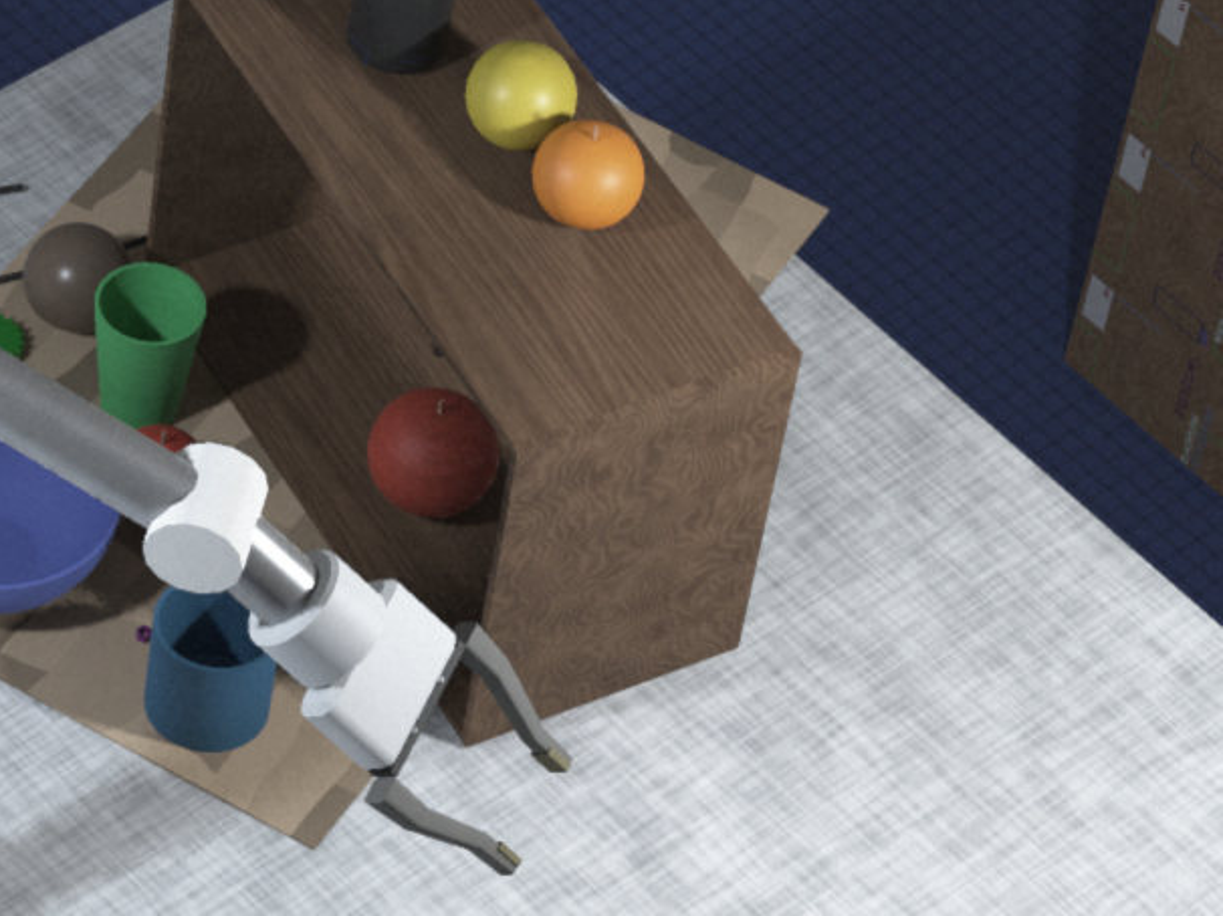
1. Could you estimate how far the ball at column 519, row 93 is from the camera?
4.07 m
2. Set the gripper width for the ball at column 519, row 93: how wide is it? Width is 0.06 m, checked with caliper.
0.06 m
